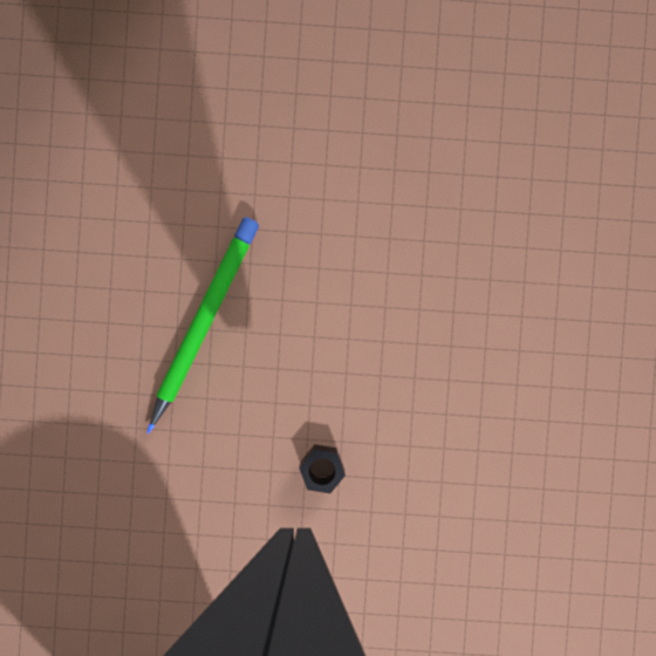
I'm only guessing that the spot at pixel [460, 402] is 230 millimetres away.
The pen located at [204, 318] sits 177 millimetres from the camera.
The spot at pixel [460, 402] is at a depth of 185 millimetres.
